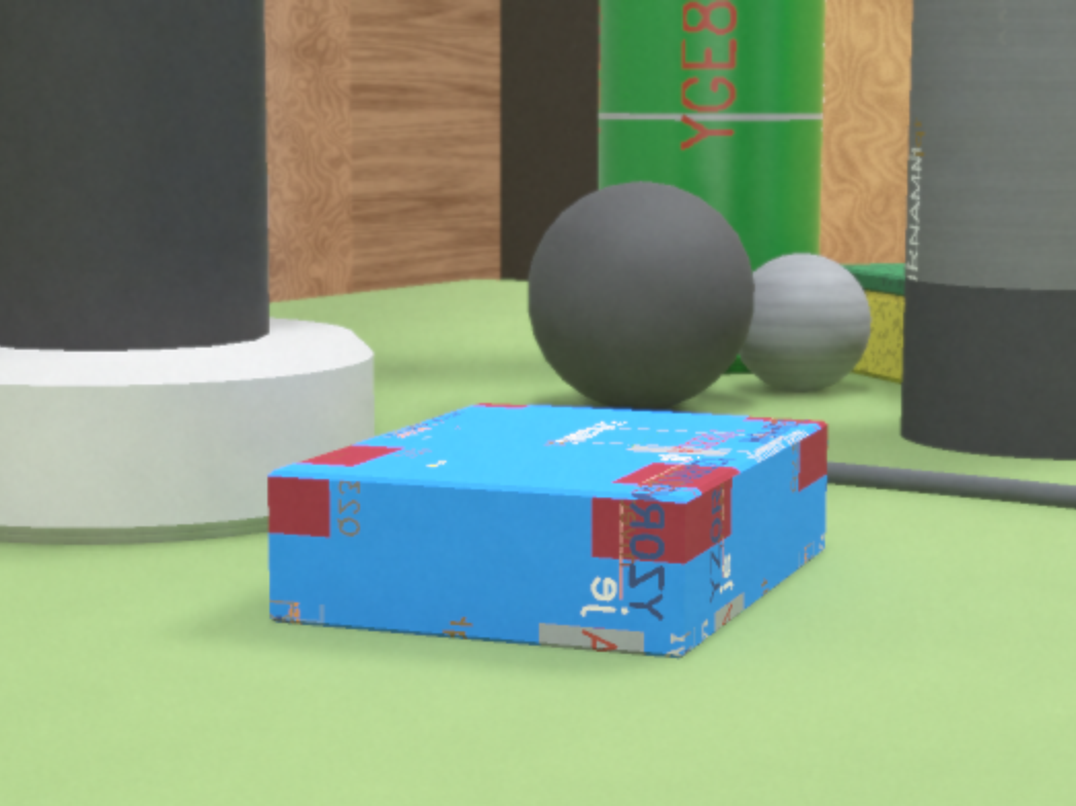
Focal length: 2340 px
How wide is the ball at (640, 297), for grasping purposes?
Approximately 6 cm.

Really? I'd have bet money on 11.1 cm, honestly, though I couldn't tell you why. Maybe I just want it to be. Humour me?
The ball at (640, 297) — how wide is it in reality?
Approximately 6 cm.

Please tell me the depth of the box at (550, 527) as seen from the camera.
Approximately 36 cm.

